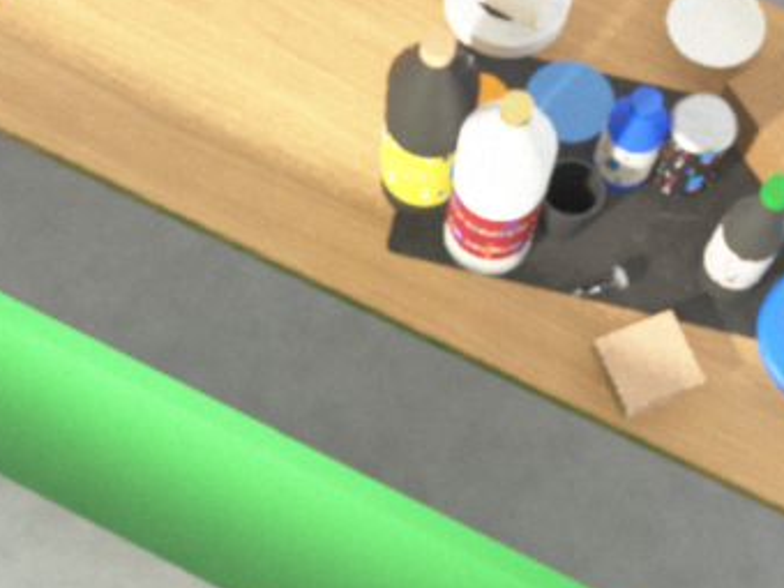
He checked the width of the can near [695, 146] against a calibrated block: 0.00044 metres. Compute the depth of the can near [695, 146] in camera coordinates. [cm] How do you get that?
0.00044 metres can't be right, so I'll go by the picture.
Actual size ≈ 5.9 cm
Edges: (666, 132), (720, 159)
Size in the image = √((720 − 666)² + (159 − 132)²) = 60 px
Focal length ≈ 1680 px
Depth = focal length × actual size ÷ size in the image = 1680 × 5.9 ÷ 60 = 165.2 cm
